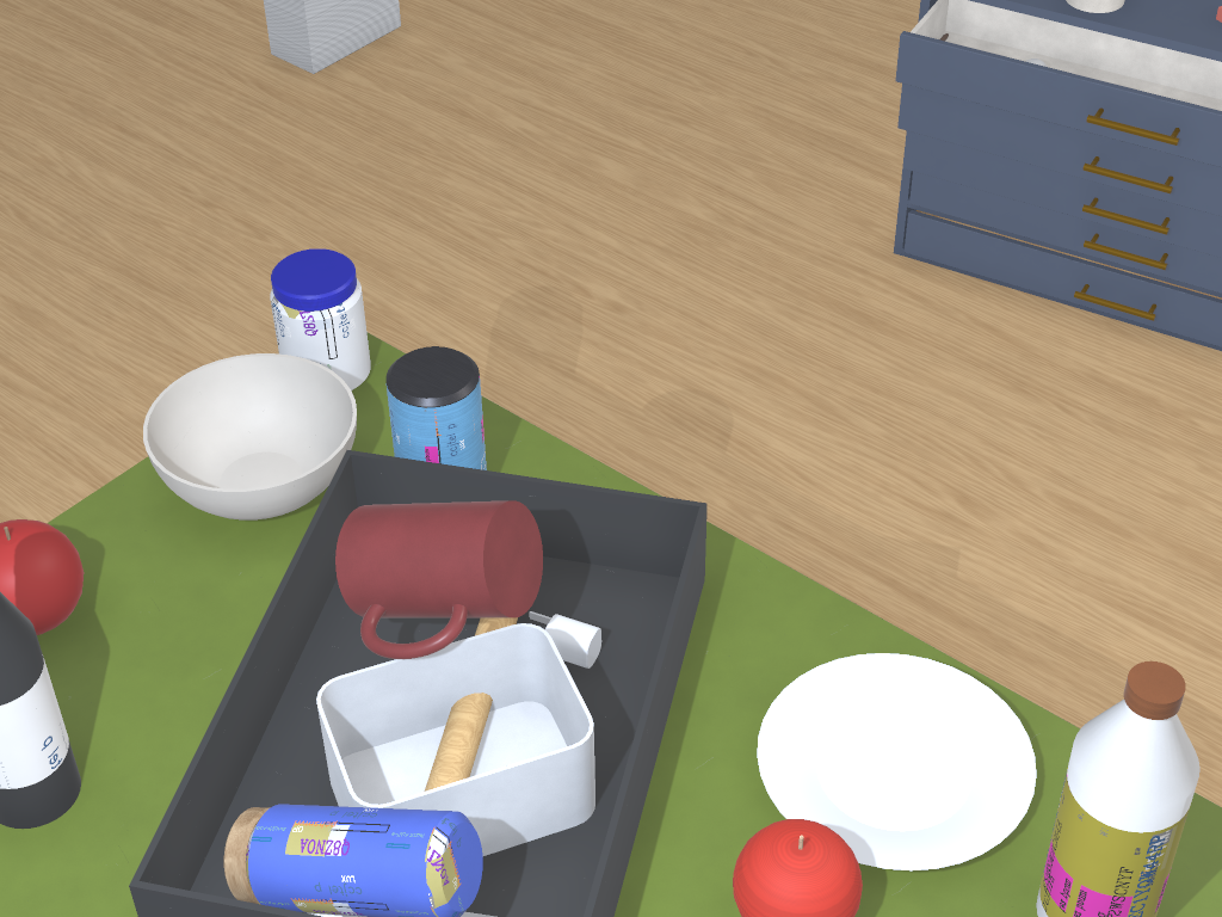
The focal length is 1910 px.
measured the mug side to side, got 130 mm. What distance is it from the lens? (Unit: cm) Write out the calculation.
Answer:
Physical size = 13.0 cm (from the question)
Edges: (338, 583), (541, 577)
Size in the image = √((541 − 338)² + (583 − 577)²) = 203 px
Distance from the camera = focal length × physical size ÷ size in the image = 1910 × 13.0 ÷ 203 = 122.3 cm
